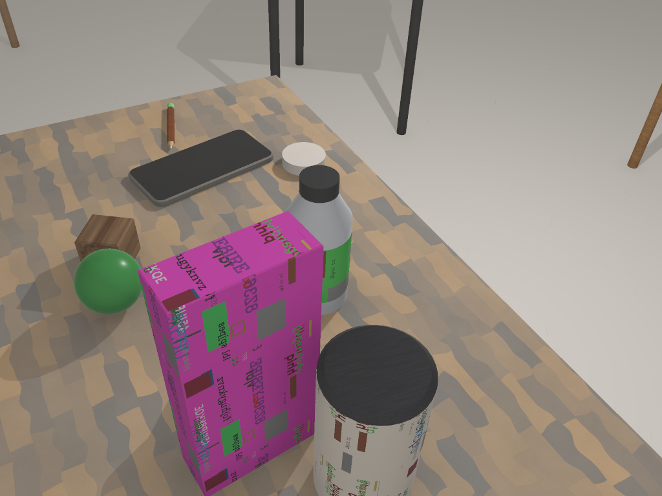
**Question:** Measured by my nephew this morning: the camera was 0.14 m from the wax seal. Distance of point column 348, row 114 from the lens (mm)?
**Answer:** Roughly 1940 millimeters

